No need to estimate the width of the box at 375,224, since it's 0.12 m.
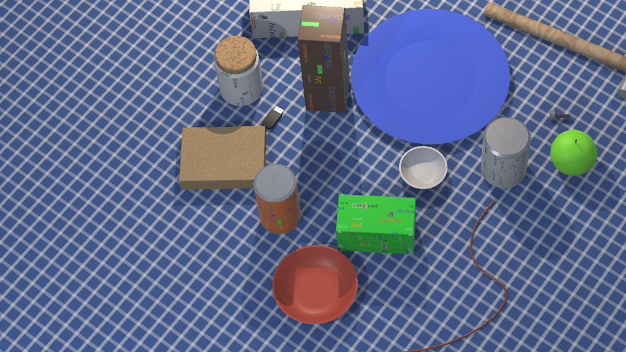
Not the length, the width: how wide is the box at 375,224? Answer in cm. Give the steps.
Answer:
Actual size = 12.0 cm (your figure)
There's nothing to calculate: the width is 12.0 cm.
